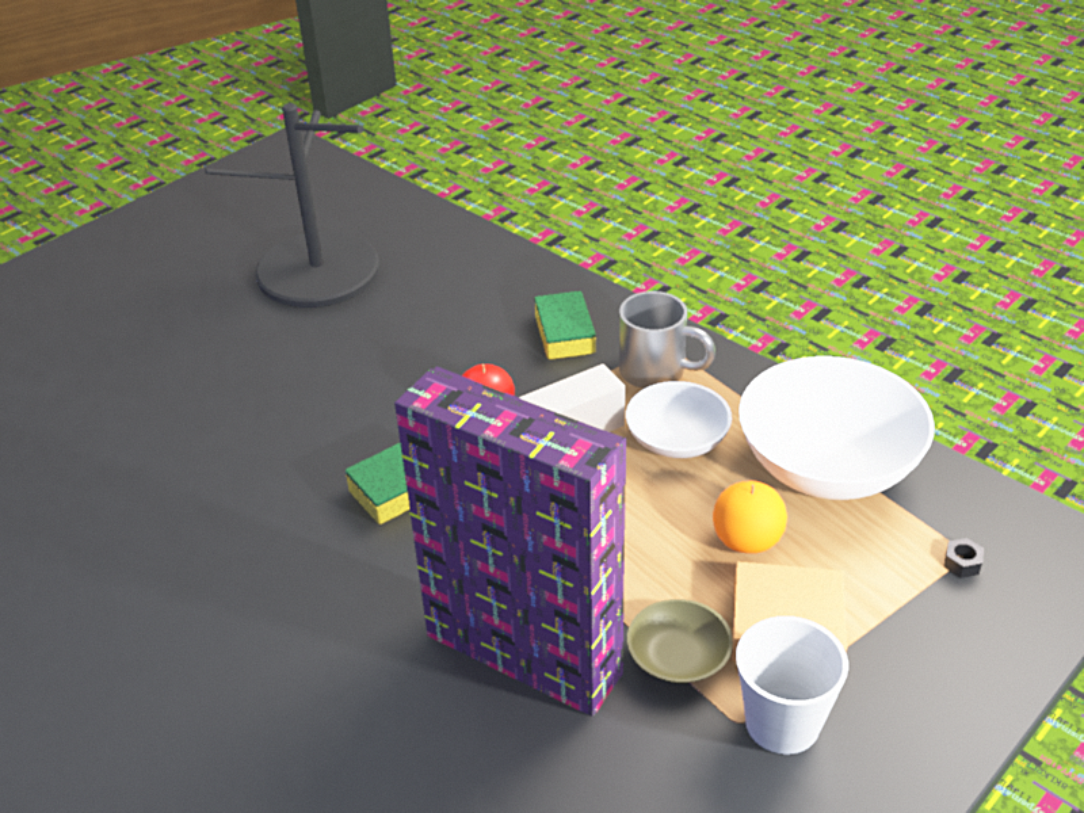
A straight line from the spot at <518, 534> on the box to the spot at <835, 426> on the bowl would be 483 mm long.
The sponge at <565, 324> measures 57 mm across.
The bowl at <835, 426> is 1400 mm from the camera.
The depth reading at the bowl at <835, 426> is 1400 mm.
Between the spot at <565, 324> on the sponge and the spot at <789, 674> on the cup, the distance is 549 mm.
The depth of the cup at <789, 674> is 1129 mm.
